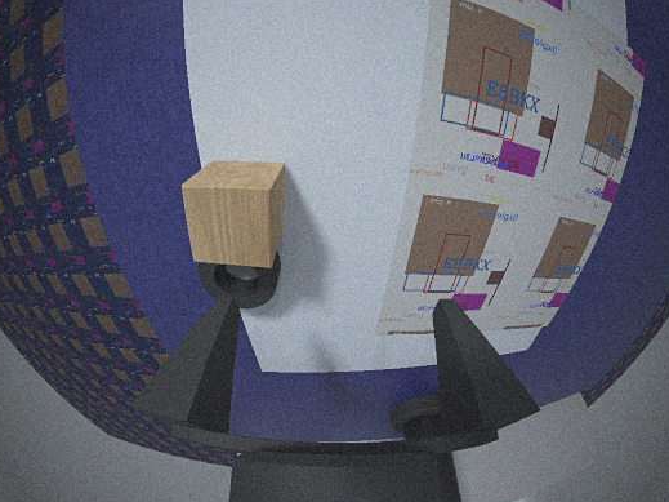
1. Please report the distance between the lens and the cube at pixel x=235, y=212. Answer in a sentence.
It's roughly 12.4 cm from the lens.
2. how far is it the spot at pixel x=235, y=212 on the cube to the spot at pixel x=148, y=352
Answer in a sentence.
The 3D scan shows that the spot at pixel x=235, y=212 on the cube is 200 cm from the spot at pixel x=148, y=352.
I get 200 cm.
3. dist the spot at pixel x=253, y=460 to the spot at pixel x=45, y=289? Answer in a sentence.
I get 237.9 cm.
